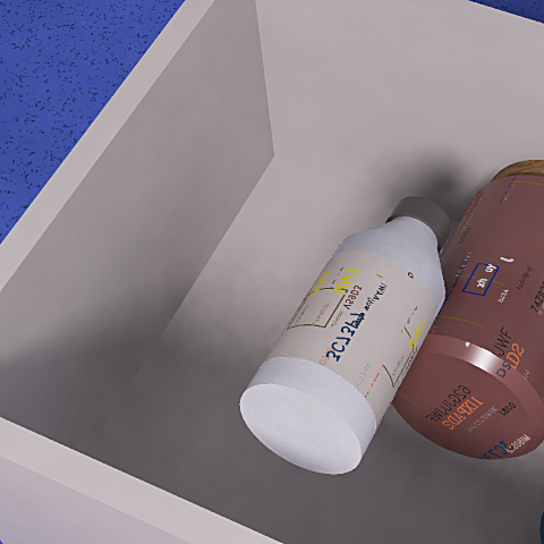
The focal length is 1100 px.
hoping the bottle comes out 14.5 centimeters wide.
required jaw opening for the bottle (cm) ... 5.4
